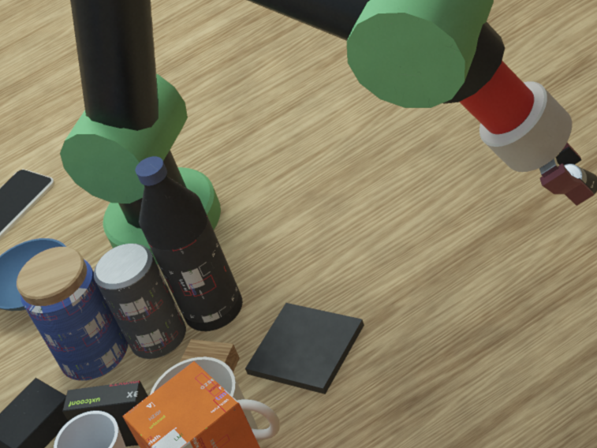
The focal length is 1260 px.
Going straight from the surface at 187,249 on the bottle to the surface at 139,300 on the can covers 0.07 m.
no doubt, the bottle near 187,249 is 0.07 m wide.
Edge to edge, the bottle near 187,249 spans 0.07 m.
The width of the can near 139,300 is 0.07 m.
